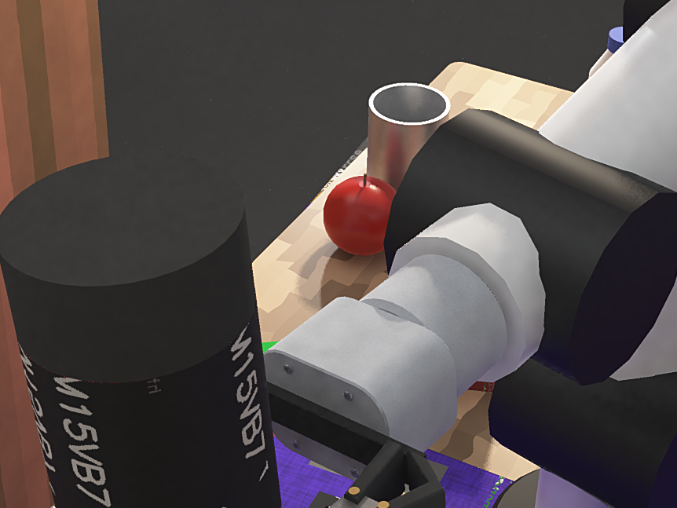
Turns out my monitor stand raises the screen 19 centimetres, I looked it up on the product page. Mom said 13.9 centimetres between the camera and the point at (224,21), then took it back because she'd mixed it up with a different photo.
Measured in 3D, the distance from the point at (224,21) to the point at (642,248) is 254.9 centimetres.
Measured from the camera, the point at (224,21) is 324.4 centimetres away.
